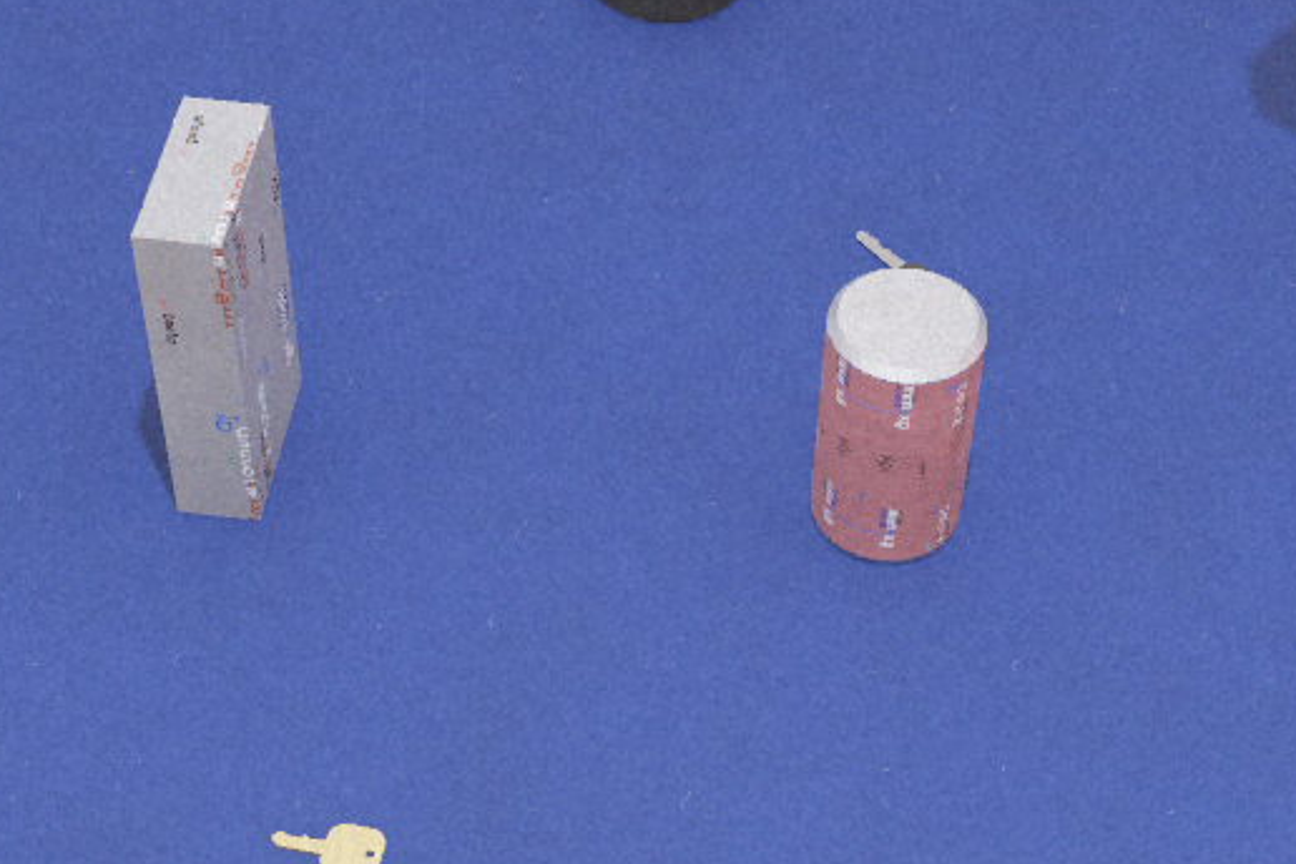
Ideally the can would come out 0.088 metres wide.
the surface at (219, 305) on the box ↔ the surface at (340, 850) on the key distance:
0.223 metres
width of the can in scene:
0.063 metres
